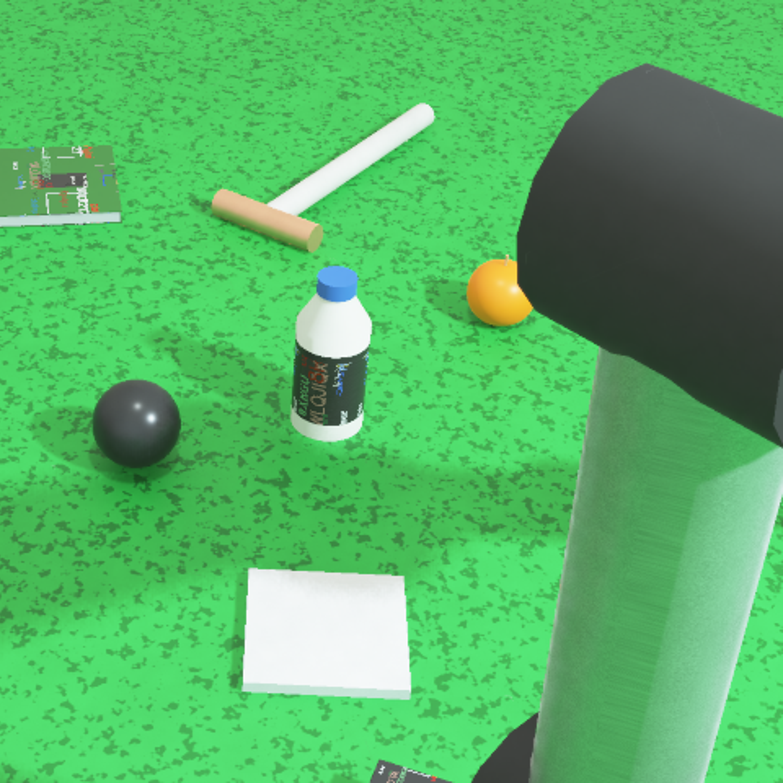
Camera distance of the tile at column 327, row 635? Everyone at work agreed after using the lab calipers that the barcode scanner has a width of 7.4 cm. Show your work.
Real size ≈ 10.6 cm
Opposite edges: (247, 630), (406, 637)
Size in the image = √((406 − 247)² + (637 − 630)²) = 159 px
Focal length ≈ 1560 px
Depth = focal length × real size / size in the image = 1560 × 10.6 / 159 = 104.0 cm
